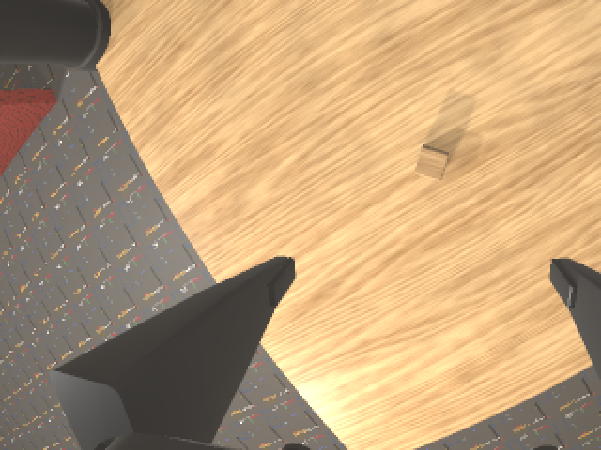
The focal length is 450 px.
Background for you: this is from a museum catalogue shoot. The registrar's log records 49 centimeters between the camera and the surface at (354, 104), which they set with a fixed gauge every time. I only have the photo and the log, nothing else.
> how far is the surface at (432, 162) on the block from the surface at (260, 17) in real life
26.6 centimeters.
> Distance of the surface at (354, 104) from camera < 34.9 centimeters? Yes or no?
No.
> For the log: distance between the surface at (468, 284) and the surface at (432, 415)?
20.5 centimeters.
